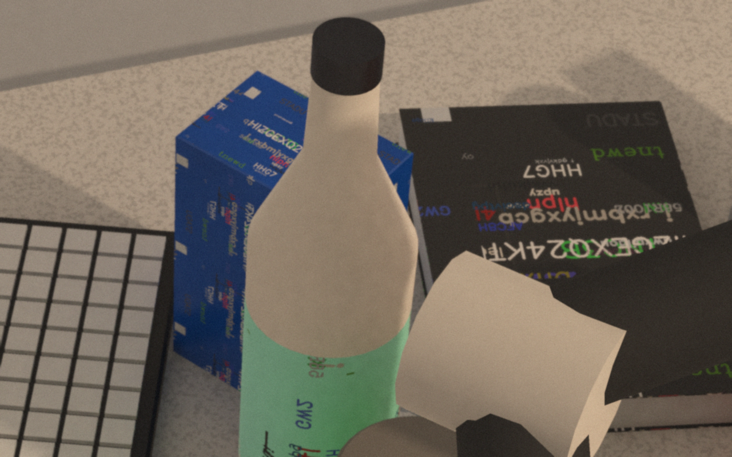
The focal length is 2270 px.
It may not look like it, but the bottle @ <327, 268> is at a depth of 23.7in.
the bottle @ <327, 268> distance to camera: 23.7in
